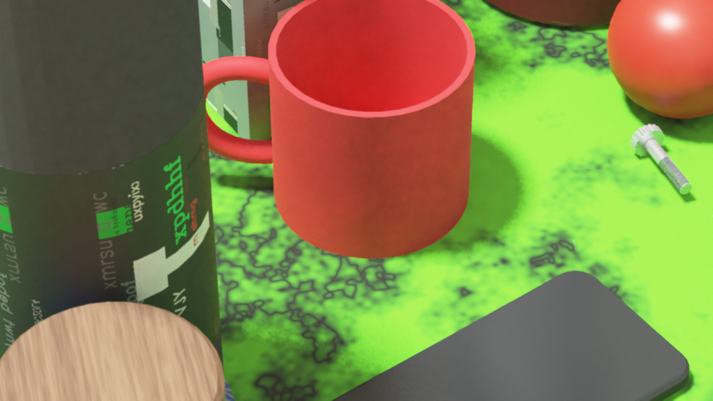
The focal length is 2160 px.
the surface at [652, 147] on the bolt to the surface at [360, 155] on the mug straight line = 14 centimeters
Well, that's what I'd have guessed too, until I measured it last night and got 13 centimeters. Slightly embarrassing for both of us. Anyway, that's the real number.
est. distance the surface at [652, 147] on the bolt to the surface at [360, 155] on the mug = 13 centimeters
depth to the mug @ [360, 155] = 76 centimeters
